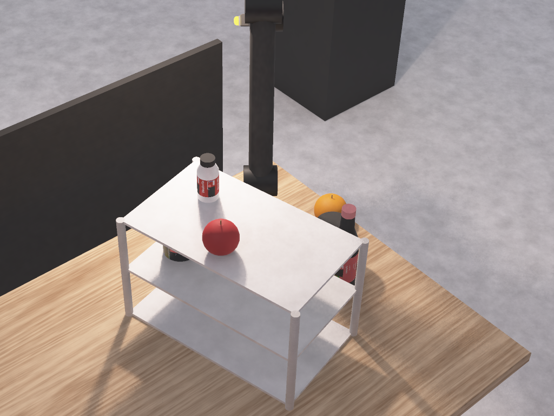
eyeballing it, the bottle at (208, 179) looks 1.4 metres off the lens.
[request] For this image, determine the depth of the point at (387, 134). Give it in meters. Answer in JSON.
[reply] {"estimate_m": 3.65}
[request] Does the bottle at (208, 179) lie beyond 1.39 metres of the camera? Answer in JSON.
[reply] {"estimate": true}
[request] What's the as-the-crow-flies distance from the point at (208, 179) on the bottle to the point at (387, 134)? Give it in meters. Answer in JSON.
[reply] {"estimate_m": 1.8}
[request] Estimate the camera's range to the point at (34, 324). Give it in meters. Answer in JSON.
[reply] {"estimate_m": 2.09}
